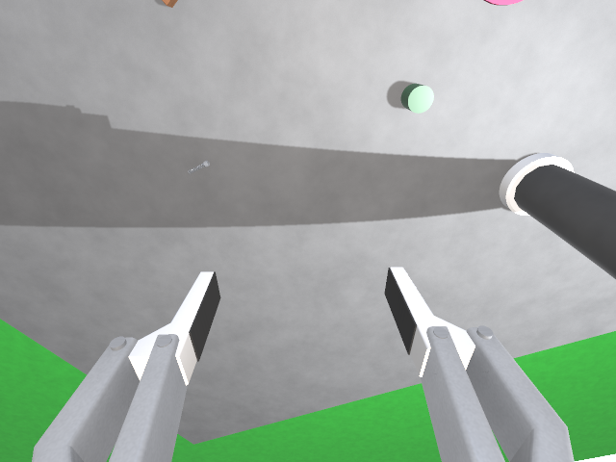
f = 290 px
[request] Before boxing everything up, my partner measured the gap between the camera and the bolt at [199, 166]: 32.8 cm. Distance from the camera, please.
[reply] 32.8 cm
